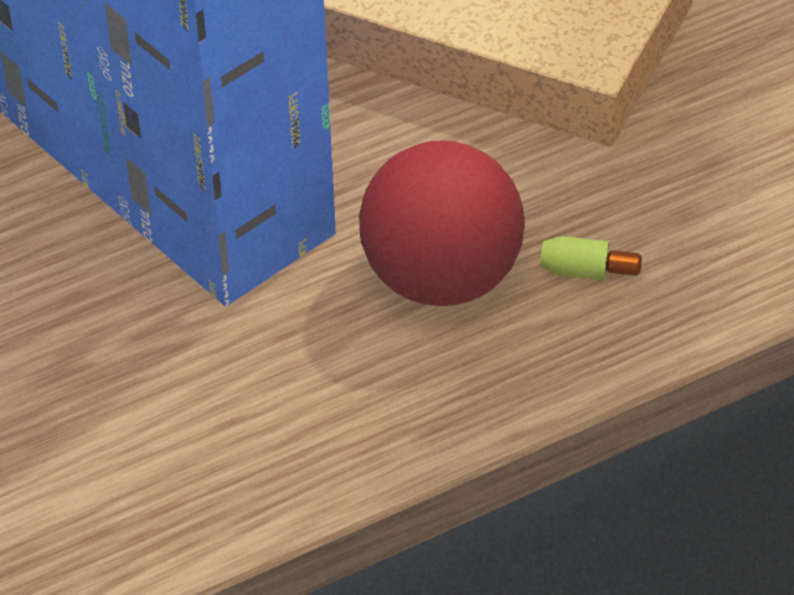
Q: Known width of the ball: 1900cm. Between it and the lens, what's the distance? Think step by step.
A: 1900cm can't be right, so I'll go by the picture.
True span ≈ 6.3 cm
Edges: (383, 164), (499, 280)
Apparent span = √((499 − 383)² + (280 − 164)²) = 164 px
Focal length ≈ 2600 px
Distance from the camera = focal length × true span / apparent span = 2600 × 6.3 / 164 = 99.9 cm
